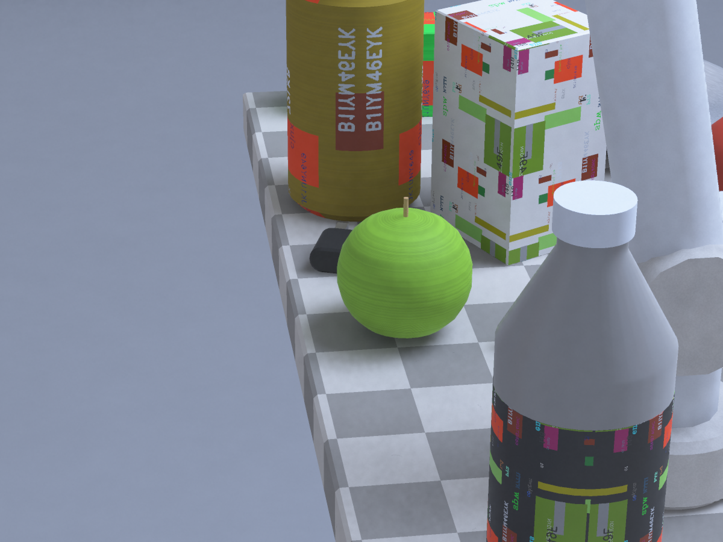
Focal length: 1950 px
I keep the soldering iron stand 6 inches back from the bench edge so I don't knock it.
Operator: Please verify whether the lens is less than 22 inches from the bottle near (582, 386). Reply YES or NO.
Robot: NO
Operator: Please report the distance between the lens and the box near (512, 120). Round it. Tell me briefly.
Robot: The depth at the box near (512, 120) is 41 inches.
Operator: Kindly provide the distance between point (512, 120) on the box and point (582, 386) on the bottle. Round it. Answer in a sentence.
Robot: Measured in 3D, the distance from point (512, 120) on the box to point (582, 386) on the bottle is 14 inches.
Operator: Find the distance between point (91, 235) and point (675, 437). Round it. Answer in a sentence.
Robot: A straight line from point (91, 235) to point (675, 437) would be 78 inches long.
